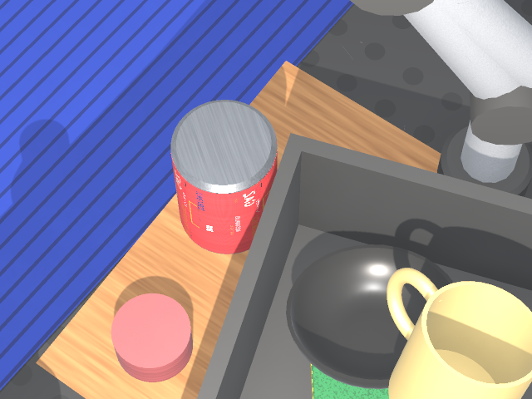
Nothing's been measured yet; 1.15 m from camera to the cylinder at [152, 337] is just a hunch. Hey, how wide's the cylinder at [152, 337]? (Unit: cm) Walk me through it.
Distance from the camera ≈ 96.2 cm
Edges: (115, 350), (190, 325)
Size in the image = √((190 - 115)² + (350 - 325)²) = 79 px
Focal length ≈ 1360 px
Actual size = distance from the camera · size in the image / focal length = 96.2 · 79 / 1360 = 5.6 cm
